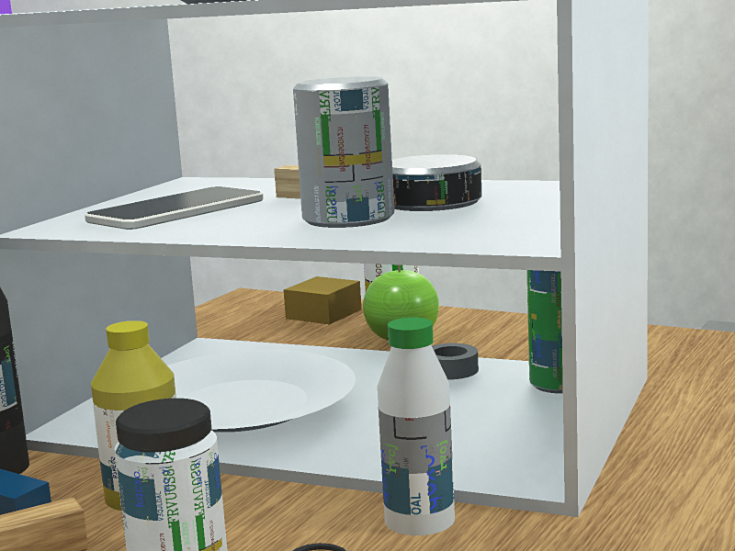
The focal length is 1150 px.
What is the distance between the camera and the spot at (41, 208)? approx. 0.982 meters
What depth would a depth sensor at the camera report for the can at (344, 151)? approx. 0.866 meters
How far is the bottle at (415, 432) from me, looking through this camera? approx. 0.758 meters
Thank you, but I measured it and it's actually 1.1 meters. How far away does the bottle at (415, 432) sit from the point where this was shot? 1.1 meters
